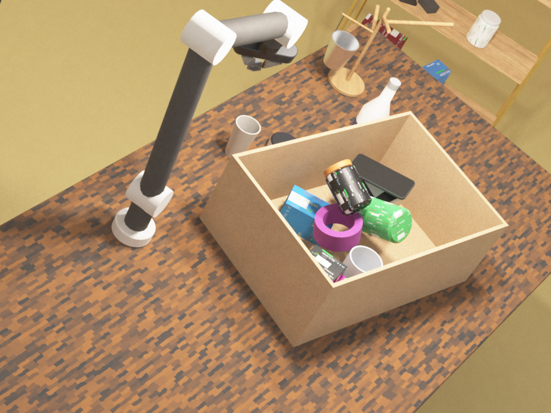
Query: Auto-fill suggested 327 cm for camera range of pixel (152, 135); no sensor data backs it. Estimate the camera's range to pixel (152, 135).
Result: Maybe 424 cm.
